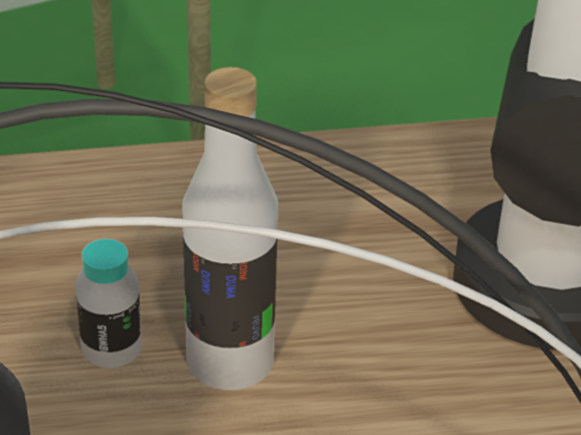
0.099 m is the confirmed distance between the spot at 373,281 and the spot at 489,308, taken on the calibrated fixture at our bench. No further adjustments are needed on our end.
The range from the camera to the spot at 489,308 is 1.105 m.
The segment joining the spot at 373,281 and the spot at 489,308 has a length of 0.099 m.
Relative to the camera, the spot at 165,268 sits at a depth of 1.162 m.
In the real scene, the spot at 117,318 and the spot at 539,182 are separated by 0.306 m, point to point.
